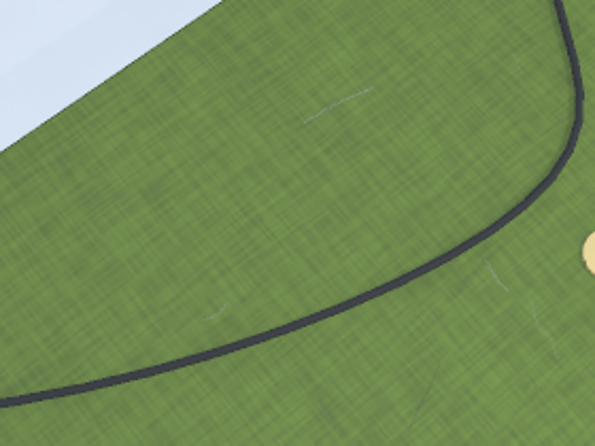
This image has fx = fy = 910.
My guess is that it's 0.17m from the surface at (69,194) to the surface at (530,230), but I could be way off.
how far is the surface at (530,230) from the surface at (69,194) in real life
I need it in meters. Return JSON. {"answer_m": 0.216}
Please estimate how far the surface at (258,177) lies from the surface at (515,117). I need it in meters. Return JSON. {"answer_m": 0.129}
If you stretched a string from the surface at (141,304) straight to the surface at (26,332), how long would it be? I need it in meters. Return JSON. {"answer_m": 0.051}
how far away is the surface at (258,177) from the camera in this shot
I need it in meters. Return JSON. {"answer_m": 0.432}
